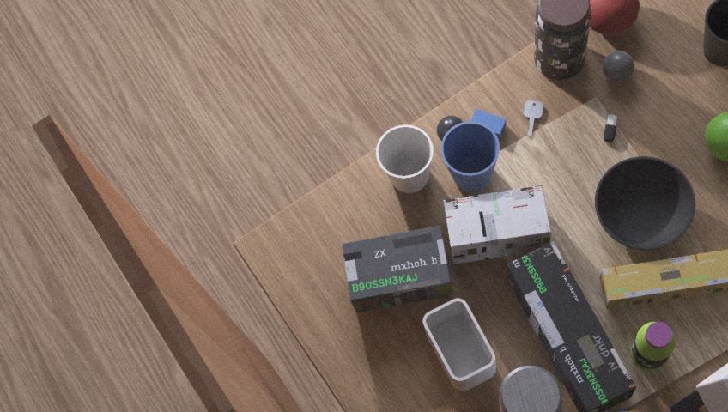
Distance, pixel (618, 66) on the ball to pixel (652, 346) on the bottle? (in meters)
They're about 0.4 meters apart.

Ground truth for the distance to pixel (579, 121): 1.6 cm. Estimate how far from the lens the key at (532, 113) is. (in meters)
1.61 meters from the camera.

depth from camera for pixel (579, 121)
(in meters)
1.6 cm can't be right. It looks like about 1.6 meters.

